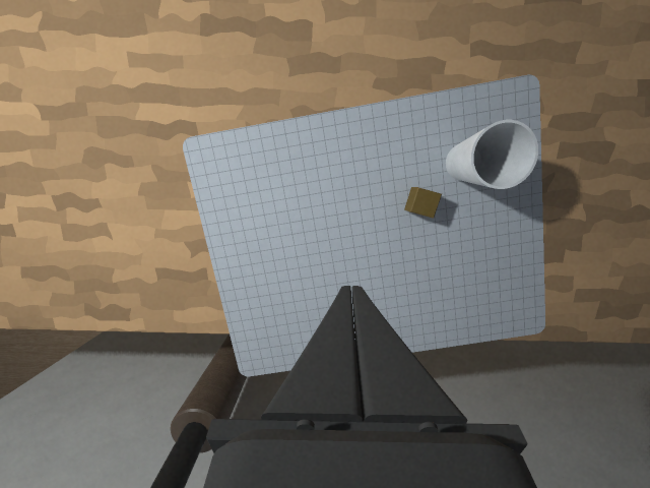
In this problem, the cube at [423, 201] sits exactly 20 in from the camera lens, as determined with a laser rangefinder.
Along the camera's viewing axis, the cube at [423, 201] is 20 in out.
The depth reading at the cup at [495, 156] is 19.4 in.
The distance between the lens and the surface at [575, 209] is 21.7 in.
